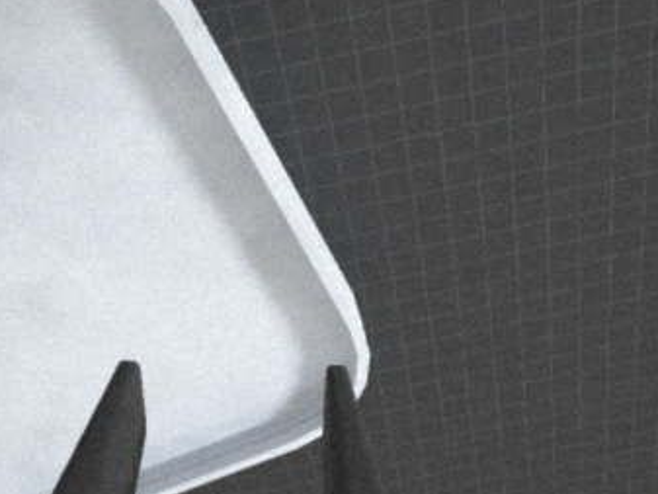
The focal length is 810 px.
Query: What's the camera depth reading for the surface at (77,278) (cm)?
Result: 22.8 centimetres
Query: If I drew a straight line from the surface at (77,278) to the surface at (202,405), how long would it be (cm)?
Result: 6.4 centimetres
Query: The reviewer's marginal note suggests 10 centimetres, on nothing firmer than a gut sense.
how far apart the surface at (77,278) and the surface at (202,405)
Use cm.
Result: 6.4 centimetres
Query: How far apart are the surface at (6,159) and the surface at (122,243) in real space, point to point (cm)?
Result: 3.9 centimetres
